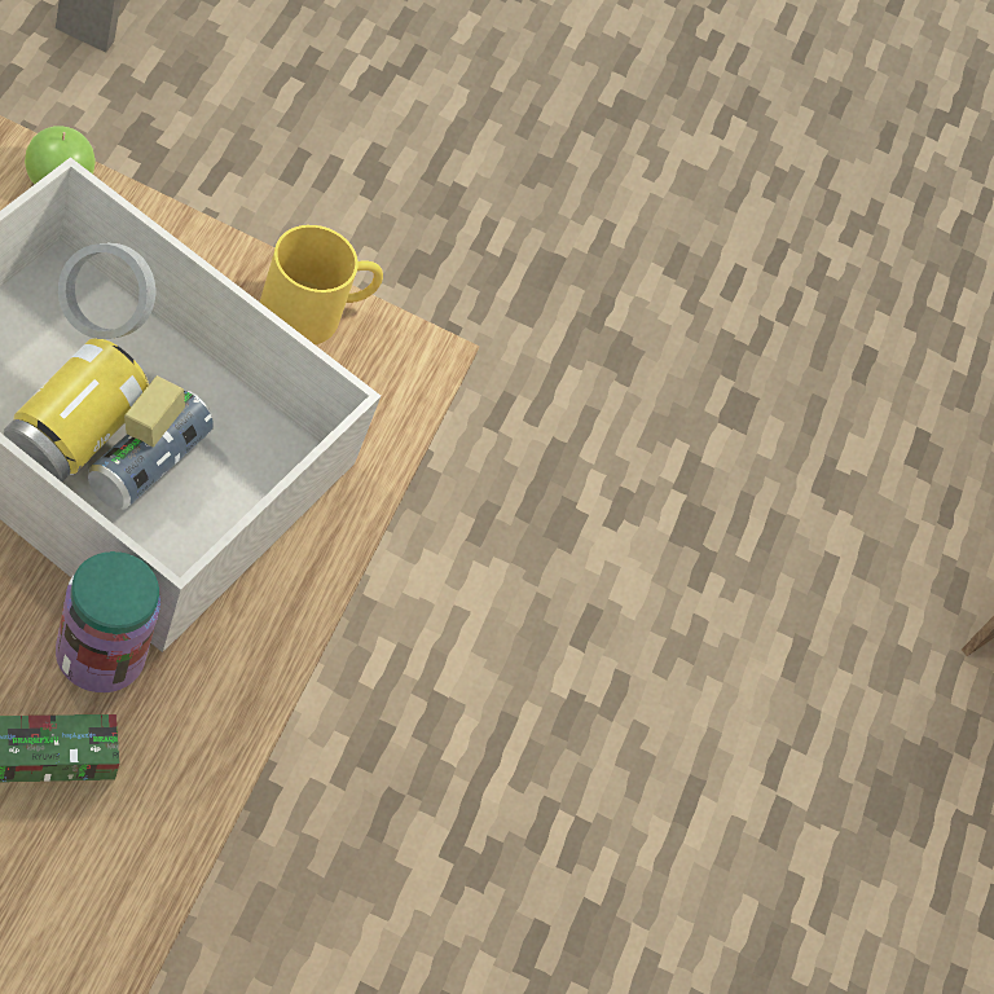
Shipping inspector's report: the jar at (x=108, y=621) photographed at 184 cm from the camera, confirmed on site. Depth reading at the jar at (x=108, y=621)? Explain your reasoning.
Depth = 184.0 cm (given)
There's nothing to calculate: the depth is 184.0 cm.
